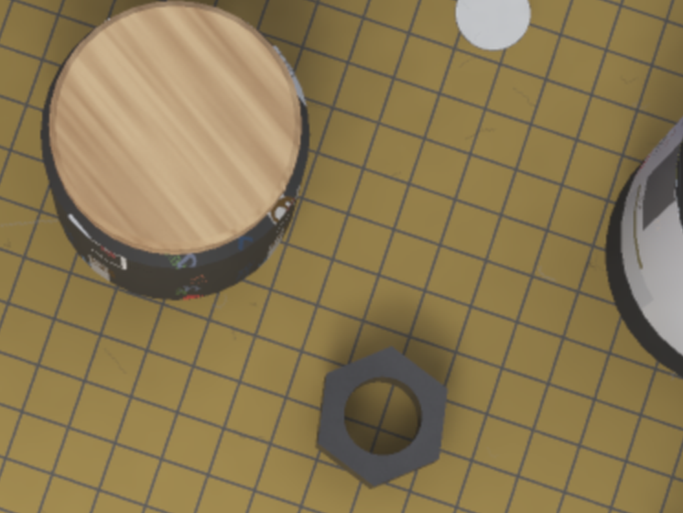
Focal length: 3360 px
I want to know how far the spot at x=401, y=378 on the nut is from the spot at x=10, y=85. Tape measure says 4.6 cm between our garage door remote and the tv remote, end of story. ~15.9 cm.
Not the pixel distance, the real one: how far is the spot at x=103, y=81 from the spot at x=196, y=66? ~2.7 cm.
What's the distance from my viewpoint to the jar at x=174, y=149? ~97.1 cm.
